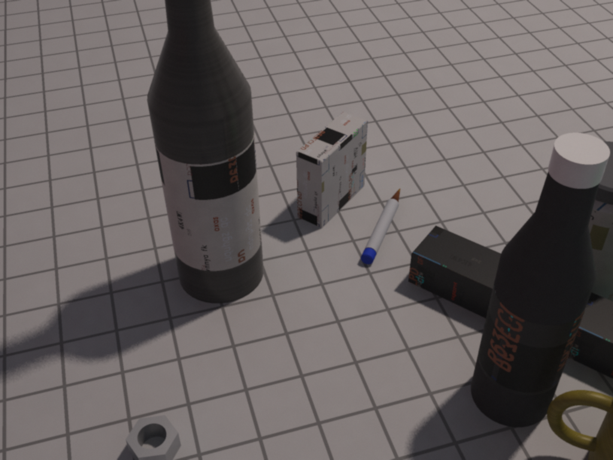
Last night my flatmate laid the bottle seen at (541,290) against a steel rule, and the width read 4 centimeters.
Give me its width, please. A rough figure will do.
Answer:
4 centimeters.
